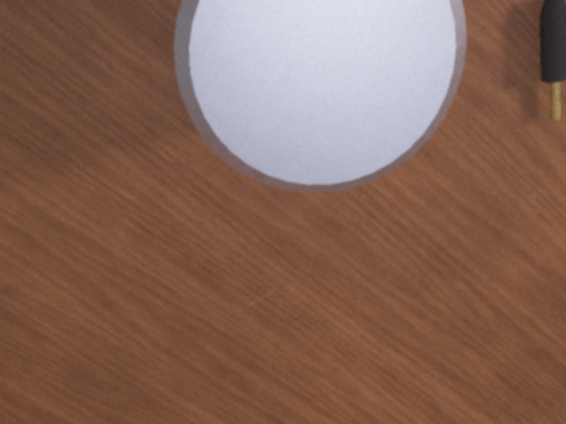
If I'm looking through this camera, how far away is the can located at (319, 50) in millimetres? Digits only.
164
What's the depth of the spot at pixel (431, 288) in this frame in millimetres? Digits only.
322
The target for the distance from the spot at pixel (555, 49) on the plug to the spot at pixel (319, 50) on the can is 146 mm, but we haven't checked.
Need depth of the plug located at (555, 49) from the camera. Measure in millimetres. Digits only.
270
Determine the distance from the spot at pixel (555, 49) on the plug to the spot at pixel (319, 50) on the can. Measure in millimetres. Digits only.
148
